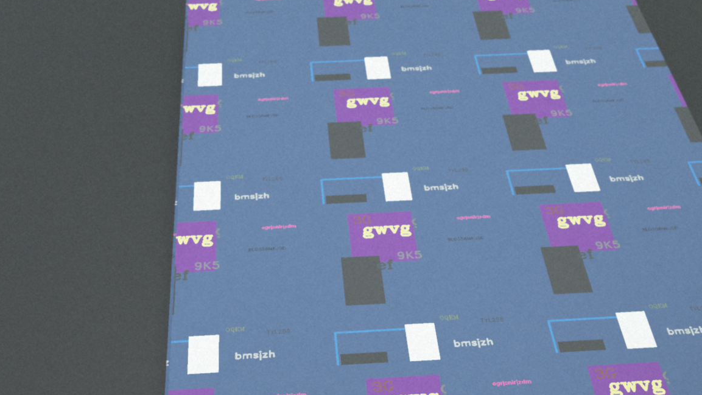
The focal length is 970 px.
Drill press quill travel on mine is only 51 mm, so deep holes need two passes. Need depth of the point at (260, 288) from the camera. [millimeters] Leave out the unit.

260

